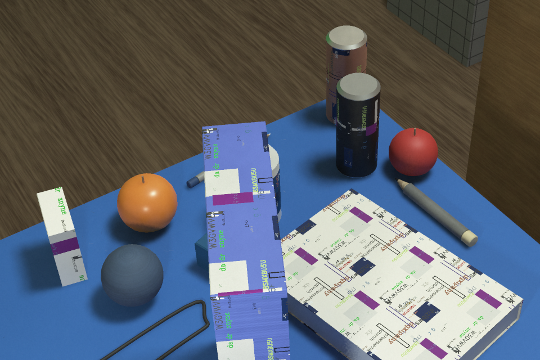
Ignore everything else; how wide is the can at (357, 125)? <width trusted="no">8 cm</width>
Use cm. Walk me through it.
Distance from the camera ≈ 116.9 cm
Edges: (336, 125), (379, 125)
Apparent size = 379 - 336 = 43 px
Focal length ≈ 950 px
Physical size = distance from the camera × apparent size / focal length = 116.9 × 43 / 950 = 5.3 cm
